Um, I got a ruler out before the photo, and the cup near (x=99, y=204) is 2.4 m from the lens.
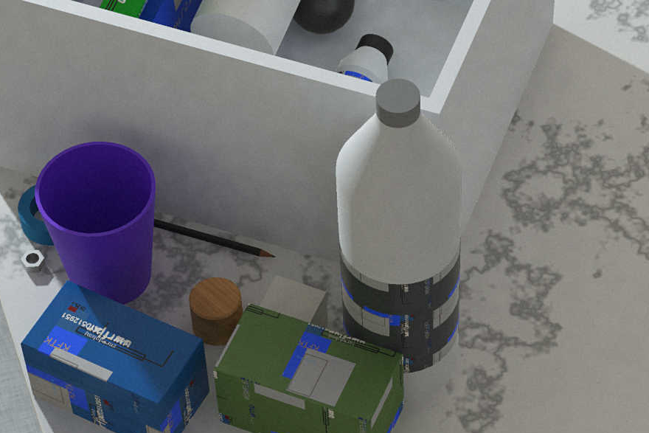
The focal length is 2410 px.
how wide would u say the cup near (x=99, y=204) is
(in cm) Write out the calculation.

Distance = 240.0 cm (given)
Edges: (43, 219), (152, 225)
Apparent span = sqrt((152 - 43)^2 + (225 - 219)^2) = 109 px
Real span = distance * apparent span / focal length = 240.0 * 109 / 2410 = 10.9 cm
